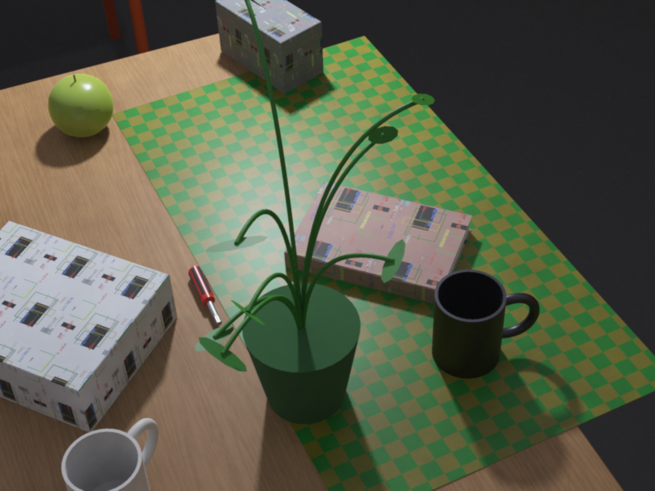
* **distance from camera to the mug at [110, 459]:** 101.6 centimeters
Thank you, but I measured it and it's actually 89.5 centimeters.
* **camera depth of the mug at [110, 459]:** 89.5 centimeters
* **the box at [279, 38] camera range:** 122.6 centimeters
